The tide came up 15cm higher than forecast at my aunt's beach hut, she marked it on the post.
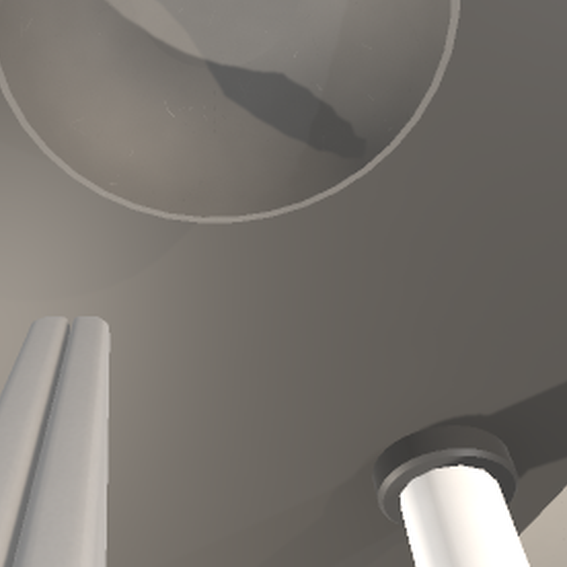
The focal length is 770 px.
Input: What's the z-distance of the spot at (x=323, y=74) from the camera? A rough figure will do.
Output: Around 33cm.
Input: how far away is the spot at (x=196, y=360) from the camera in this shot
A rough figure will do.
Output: That's 46cm.
